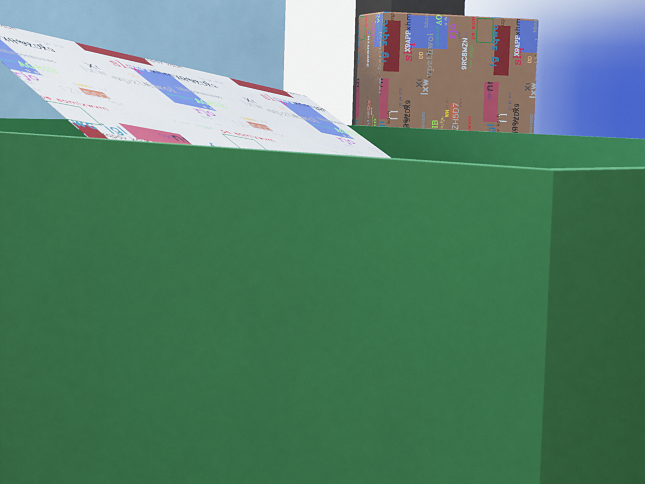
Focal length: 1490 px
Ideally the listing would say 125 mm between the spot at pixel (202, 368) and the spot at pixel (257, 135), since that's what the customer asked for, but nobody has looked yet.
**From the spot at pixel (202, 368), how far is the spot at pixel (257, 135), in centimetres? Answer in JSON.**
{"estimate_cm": 23.2}

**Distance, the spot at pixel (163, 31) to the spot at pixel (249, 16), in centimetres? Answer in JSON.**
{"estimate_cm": 8.2}

